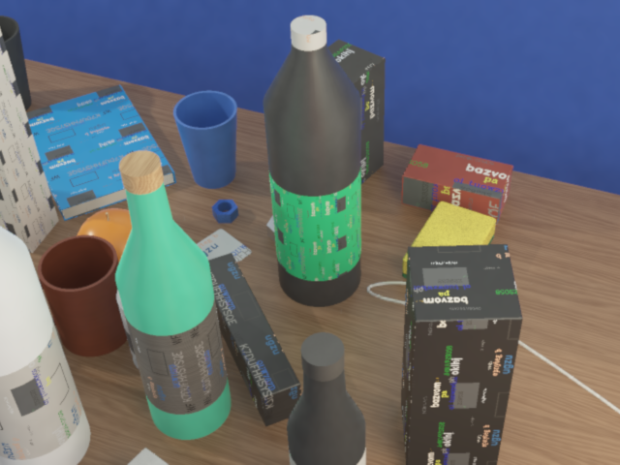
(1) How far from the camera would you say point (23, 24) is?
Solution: 158.5cm
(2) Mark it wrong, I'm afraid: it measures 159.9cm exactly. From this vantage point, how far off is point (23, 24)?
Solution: 159.9cm
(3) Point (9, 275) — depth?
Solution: 72.1cm
